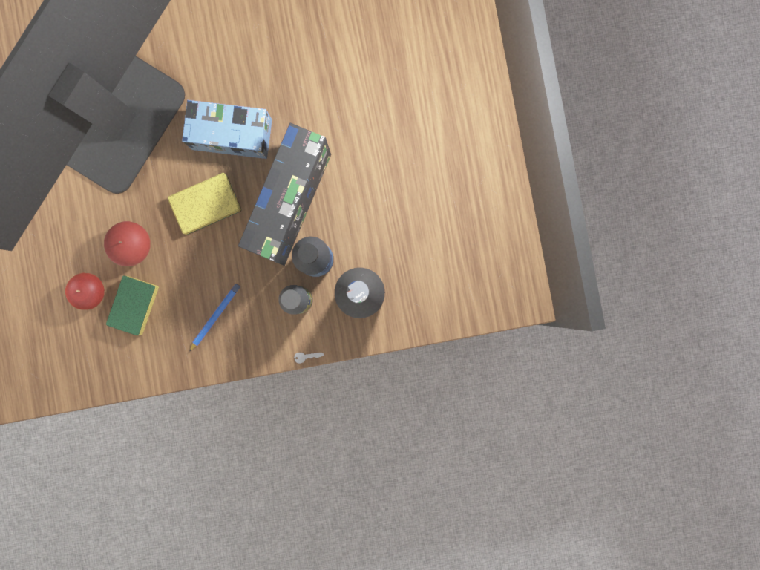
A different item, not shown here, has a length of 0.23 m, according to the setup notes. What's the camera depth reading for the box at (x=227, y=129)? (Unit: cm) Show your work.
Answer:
True span ≈ 13.8 cm
Edge pixels: (184, 124), (269, 134)
Span in the image = √((269 − 184)² + (134 − 124)²) = 86 px
Focal length ≈ 900 px
Distance = focal length × true span / span in the image = 900 × 13.8 / 86 = 144.4 cm
